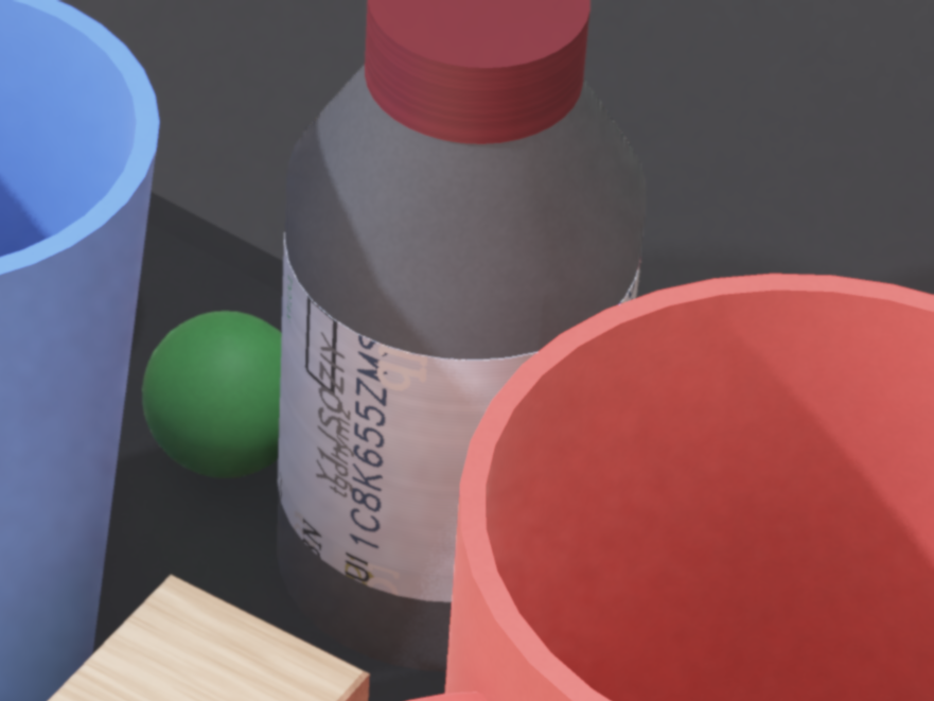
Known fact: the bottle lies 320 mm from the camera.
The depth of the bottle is 320 mm.
